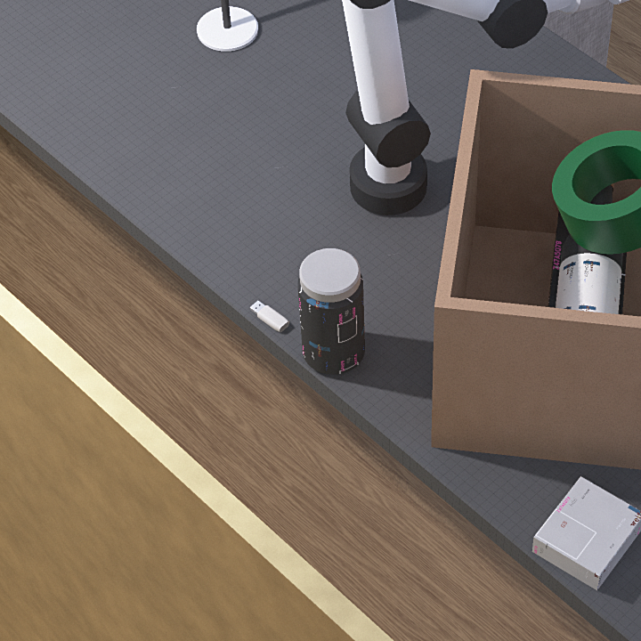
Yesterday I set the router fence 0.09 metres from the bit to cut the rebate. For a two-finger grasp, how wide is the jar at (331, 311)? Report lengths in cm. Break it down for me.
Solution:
Depth ≈ 173.8 cm
Edge pixels: (300, 313), (363, 310)
Apparent size = sqrt((363 - 300)^2 + (313 - 310)^2) = 63 px
Focal length ≈ 1800 px
Actual size = depth * apparent size / focal length = 173.8 * 63 / 1800 = 6.1 cm
